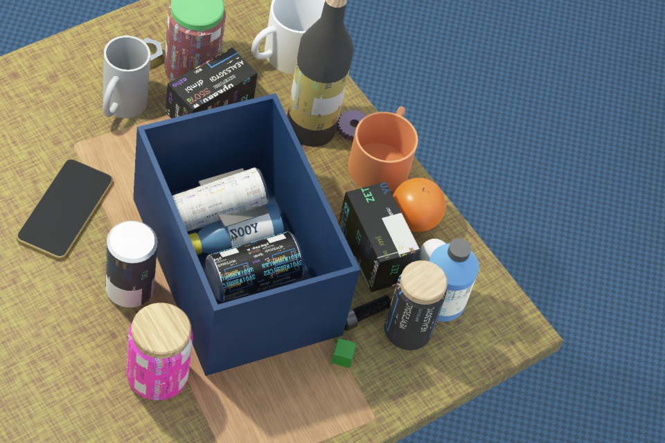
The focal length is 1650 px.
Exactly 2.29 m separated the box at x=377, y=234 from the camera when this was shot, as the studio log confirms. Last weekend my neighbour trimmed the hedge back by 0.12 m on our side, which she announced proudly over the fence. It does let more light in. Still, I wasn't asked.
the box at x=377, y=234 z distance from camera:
2.29 m.
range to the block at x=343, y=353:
2.24 m.
